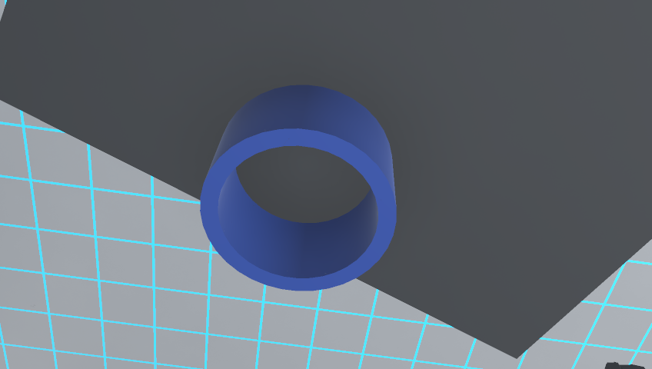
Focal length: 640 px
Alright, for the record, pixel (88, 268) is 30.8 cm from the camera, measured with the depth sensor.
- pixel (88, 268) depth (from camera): 30.8 cm.
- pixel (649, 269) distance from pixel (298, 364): 17.8 cm.
